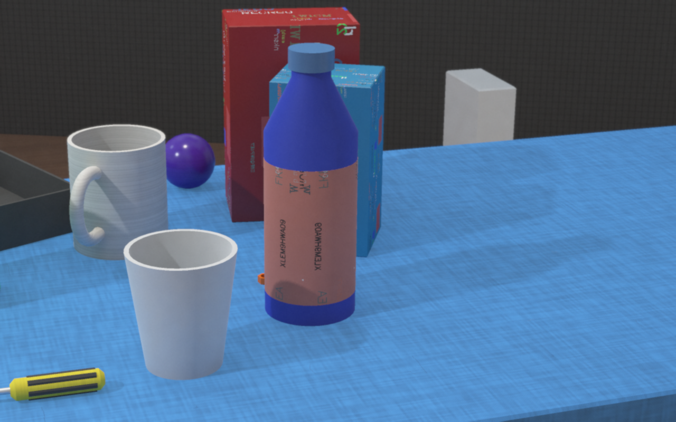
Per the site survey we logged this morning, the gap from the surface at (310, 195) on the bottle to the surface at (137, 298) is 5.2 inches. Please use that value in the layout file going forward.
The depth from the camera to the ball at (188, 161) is 43 inches.
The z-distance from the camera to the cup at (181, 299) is 29.8 inches.
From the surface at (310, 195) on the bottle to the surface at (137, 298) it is 5.2 inches.
